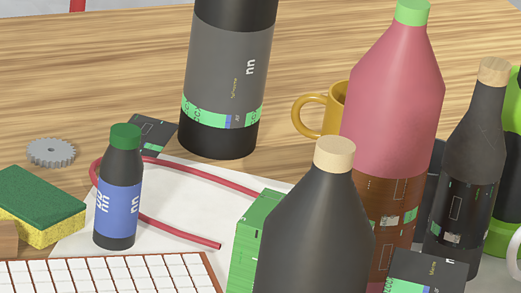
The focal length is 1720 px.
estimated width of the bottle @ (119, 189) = 4 centimeters
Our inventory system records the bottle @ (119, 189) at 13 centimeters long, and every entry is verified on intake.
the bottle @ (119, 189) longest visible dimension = 13 centimeters
